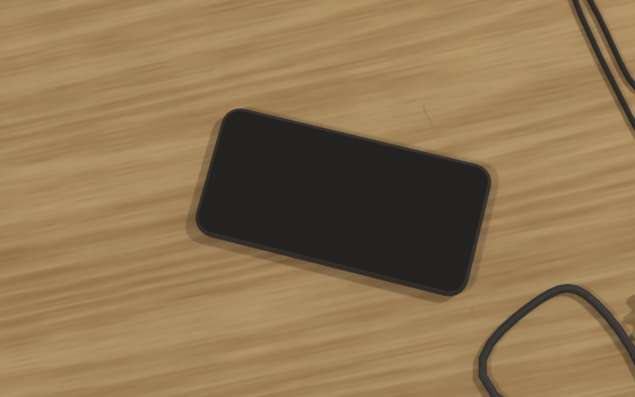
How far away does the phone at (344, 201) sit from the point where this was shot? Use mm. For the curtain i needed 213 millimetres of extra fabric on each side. 665
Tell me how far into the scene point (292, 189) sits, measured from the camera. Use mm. 668
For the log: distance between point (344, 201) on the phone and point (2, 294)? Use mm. 202
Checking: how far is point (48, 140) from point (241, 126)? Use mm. 114
